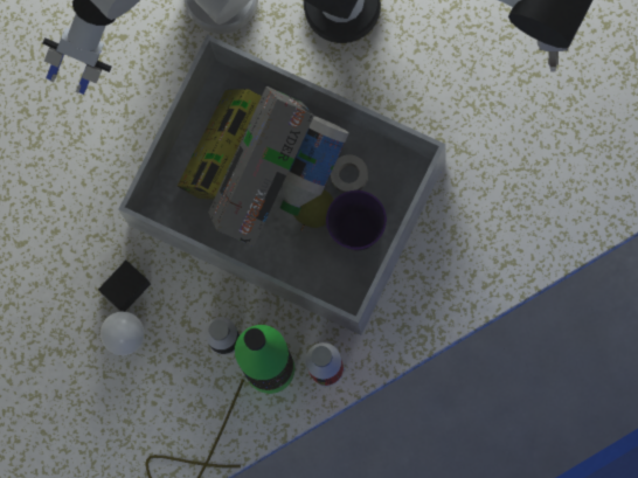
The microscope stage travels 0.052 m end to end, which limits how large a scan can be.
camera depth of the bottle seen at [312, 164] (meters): 3.8
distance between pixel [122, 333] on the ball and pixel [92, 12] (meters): 0.5
